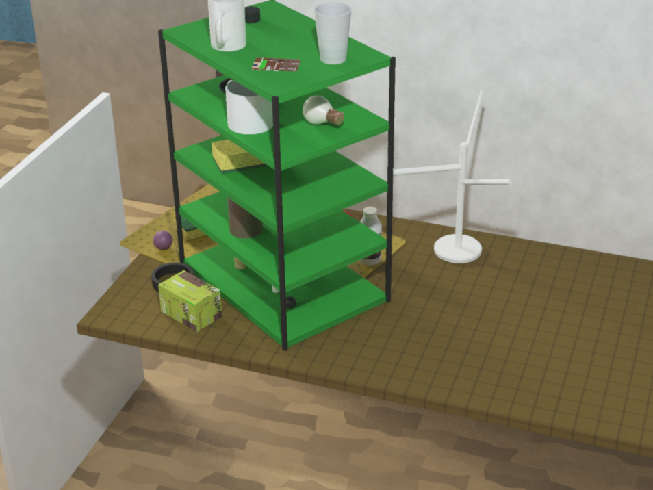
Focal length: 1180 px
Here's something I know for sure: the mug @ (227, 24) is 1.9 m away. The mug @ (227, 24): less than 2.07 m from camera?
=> Yes
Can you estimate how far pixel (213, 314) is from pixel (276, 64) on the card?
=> 0.48 m
